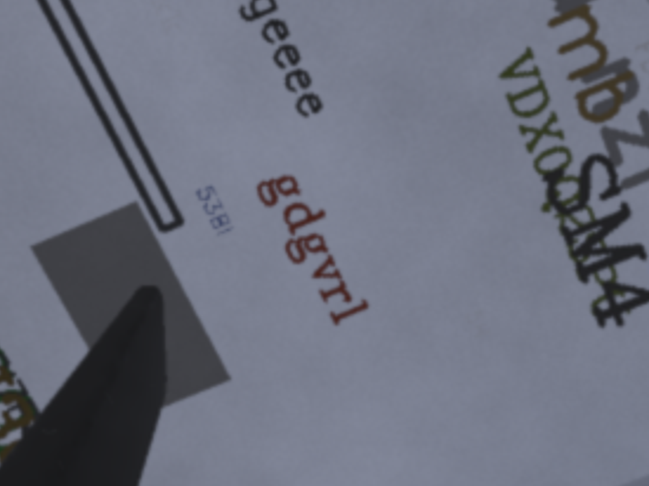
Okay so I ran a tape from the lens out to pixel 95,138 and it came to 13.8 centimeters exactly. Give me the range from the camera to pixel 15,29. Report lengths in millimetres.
132
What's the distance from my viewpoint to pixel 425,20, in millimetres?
132
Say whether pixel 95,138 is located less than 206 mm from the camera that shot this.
yes
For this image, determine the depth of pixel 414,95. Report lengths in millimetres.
136
